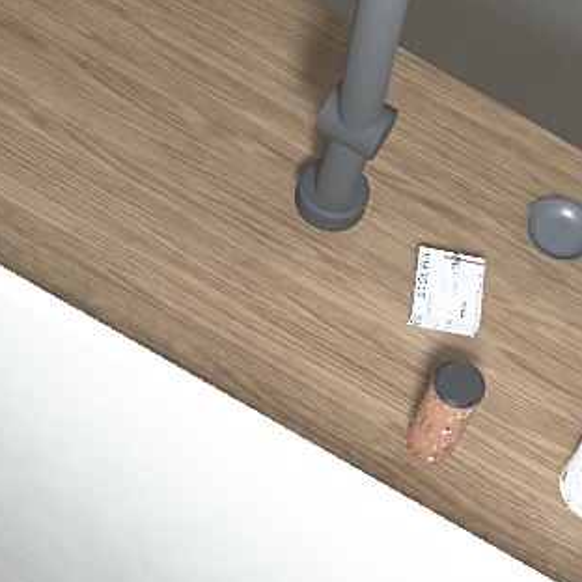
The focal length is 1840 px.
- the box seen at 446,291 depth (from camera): 197 cm.
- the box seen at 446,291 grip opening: 7 cm.
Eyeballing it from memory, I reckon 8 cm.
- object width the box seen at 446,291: 7 cm.
